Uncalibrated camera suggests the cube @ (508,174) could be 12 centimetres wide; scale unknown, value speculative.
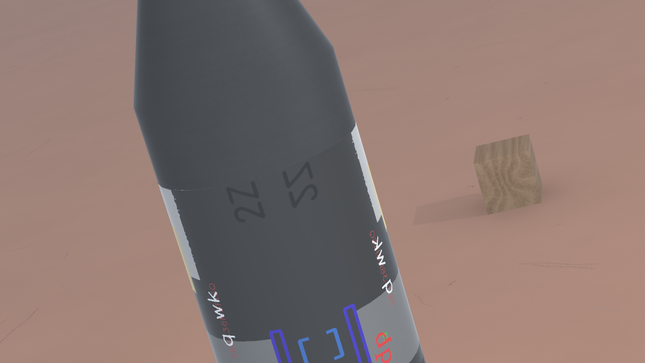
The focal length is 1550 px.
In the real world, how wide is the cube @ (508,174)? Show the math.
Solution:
Distance: about 69.2 cm
Edge pixels: (478, 181), (537, 167)
Size in the image = sqrt((537 - 478)^2 + (181 - 167)^2) = 61 px
True size = distance * size in the image / focal length = 69.2 * 61 / 1550 = 2.7 cm
